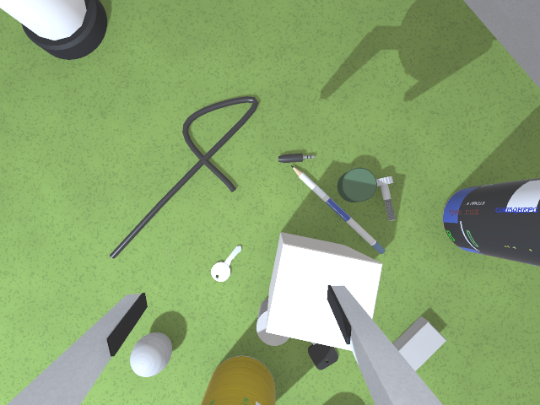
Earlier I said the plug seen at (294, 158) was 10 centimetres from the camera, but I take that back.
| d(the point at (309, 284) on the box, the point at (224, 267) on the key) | 12.5 centimetres |
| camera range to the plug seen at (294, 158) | 26.3 centimetres |
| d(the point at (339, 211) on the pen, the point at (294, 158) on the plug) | 7.9 centimetres |
